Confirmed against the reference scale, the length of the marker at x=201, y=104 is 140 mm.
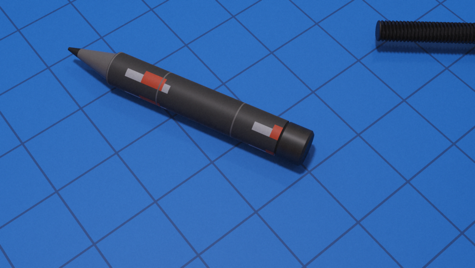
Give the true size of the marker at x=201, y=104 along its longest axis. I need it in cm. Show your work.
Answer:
Real size ≈ 14.0 cm (your figure)
There's nothing to calculate: the length is 14.0 cm.
